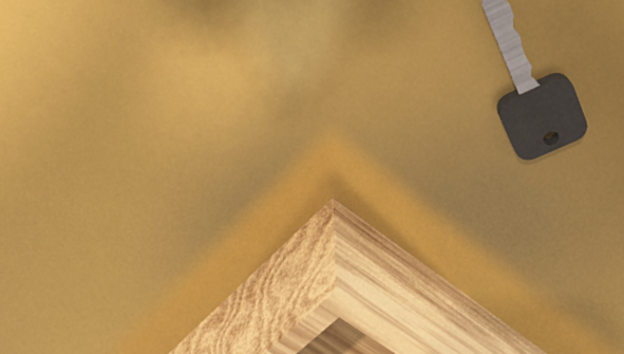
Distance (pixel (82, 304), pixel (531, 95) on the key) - 137 millimeters
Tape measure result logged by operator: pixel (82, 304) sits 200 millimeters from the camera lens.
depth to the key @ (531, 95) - 161 millimeters
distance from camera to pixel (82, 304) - 200 millimeters
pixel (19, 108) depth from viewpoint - 167 millimeters
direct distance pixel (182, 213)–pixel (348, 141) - 49 millimeters
